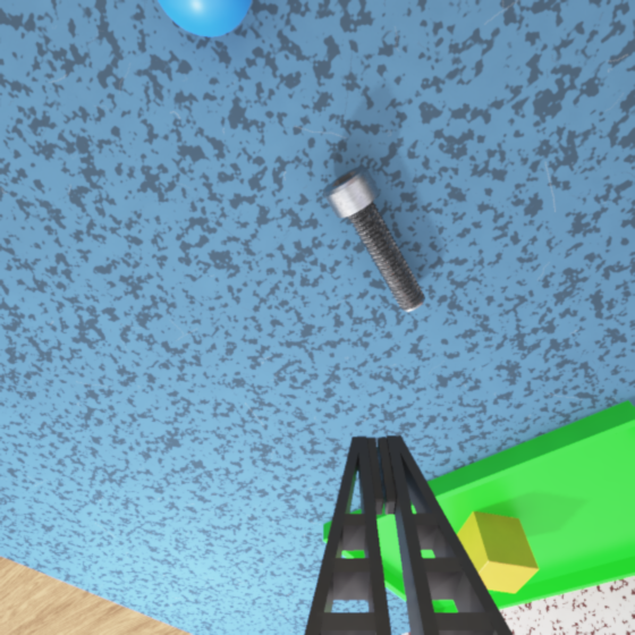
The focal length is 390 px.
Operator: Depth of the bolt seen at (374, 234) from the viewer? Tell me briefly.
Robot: Seen from the camera, the bolt seen at (374, 234) lies at a depth of 0.202 m.
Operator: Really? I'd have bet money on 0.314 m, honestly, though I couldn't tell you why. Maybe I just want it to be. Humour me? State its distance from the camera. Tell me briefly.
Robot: The distance between the lens and the bolt seen at (374, 234) is 0.202 m.
